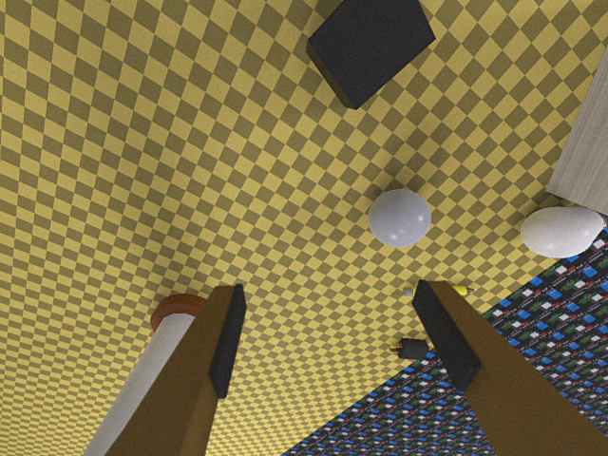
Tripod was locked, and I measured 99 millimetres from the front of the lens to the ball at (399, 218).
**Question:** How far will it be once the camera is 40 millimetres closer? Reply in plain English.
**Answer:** It works out to 59 millimetres.

